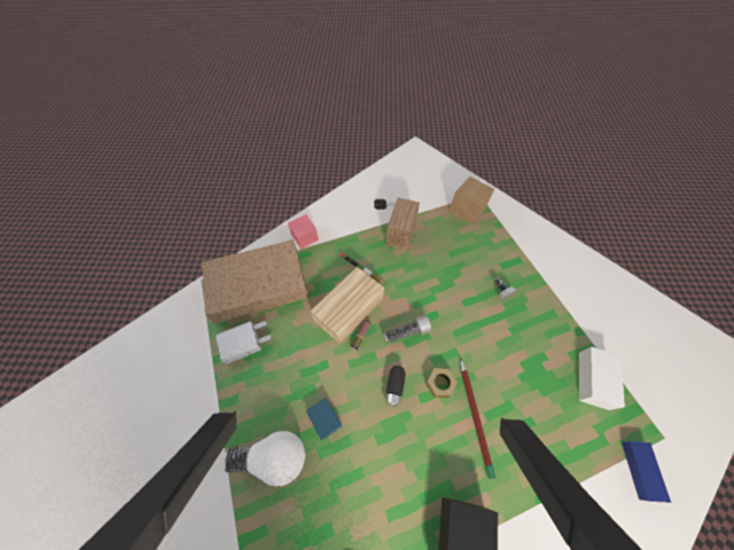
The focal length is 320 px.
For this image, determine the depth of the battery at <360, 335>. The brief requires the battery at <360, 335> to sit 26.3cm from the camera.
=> 43.4cm
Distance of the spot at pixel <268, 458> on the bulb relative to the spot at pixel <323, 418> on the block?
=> 7.4cm
